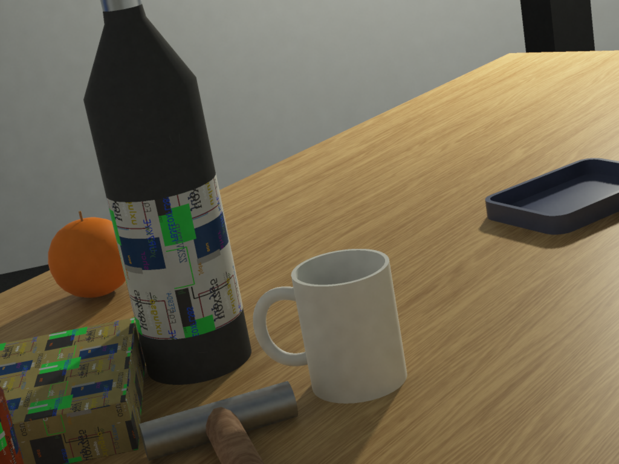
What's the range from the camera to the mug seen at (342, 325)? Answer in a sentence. The mug seen at (342, 325) has a depth from the camera of 81.9 cm.
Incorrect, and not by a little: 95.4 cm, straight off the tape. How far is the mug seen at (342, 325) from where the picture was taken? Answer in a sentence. In camera coordinates, the mug seen at (342, 325) has a depth of 95.4 cm.
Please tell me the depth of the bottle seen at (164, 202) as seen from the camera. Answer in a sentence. The z-distance from the camera to the bottle seen at (164, 202) is 101.3 cm.
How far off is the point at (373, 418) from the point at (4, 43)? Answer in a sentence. The point at (4, 43) and the point at (373, 418) are 364.2 cm apart.
